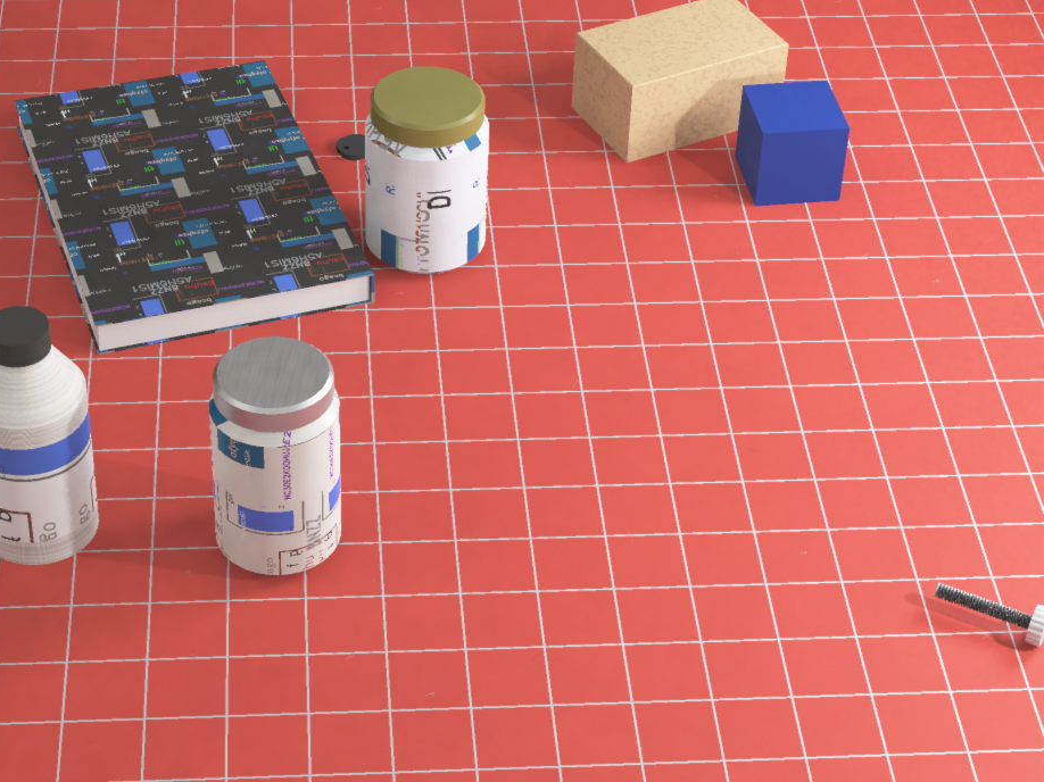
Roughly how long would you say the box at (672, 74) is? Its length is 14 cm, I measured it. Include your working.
Actual span = 14.0 cm (your figure)
So the length is 14.0 cm.
